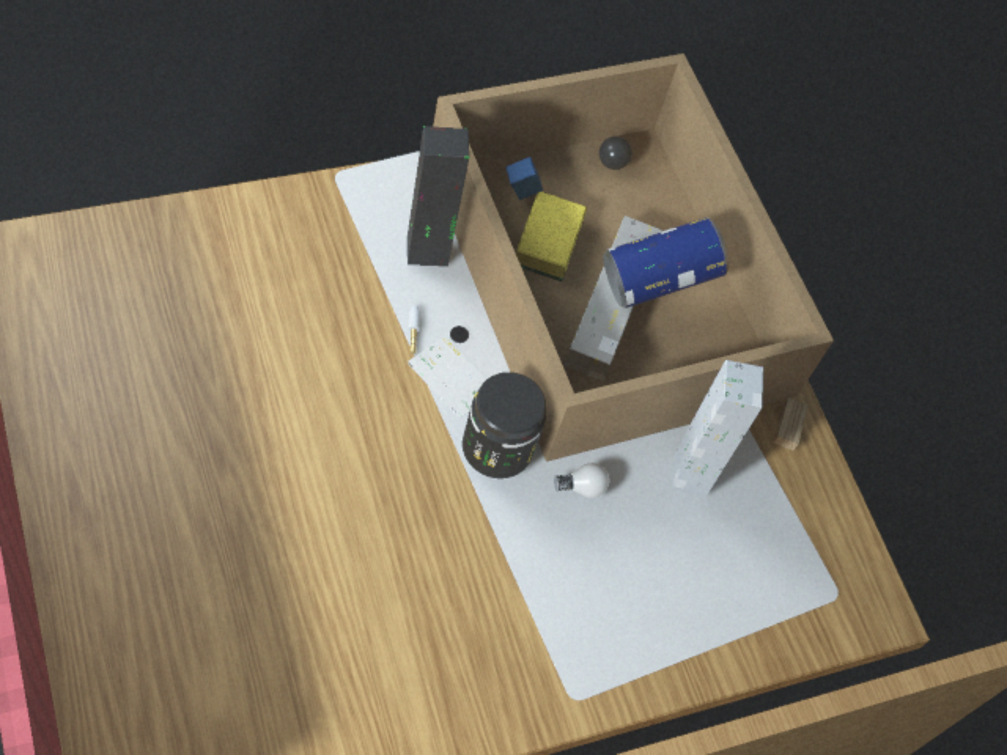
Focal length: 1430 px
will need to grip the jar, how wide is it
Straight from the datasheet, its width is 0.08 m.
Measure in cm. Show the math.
True size ≈ 8.0 cm (given)
Answer: 8.0 cm
